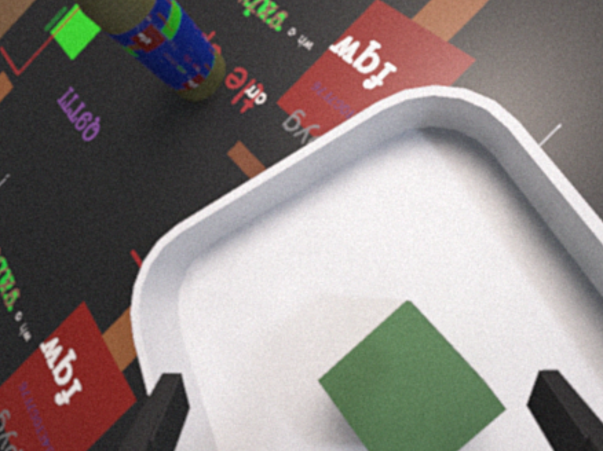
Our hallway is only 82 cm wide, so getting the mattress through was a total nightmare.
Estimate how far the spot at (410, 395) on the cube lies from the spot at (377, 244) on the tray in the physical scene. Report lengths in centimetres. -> about 9.2 cm
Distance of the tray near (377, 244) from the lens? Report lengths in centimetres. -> about 21.5 cm
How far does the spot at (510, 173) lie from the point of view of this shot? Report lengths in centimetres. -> about 19.6 cm
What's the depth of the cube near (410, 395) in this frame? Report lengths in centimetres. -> about 14.4 cm
